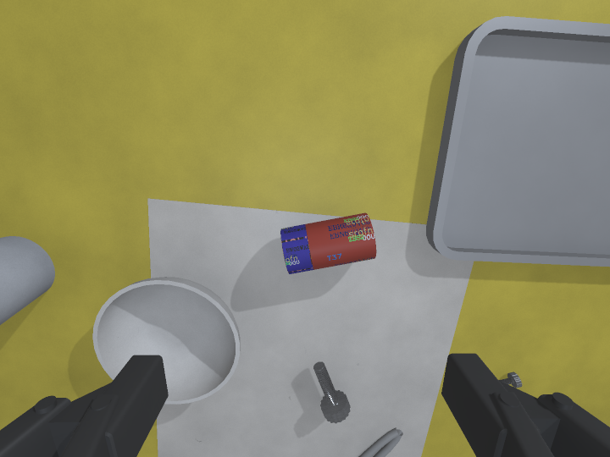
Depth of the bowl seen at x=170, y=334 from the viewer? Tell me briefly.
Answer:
Approximately 23.8 centimetres.
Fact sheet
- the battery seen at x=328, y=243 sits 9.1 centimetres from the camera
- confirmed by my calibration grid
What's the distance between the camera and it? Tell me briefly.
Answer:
According to the information above, 9.1 centimetres.
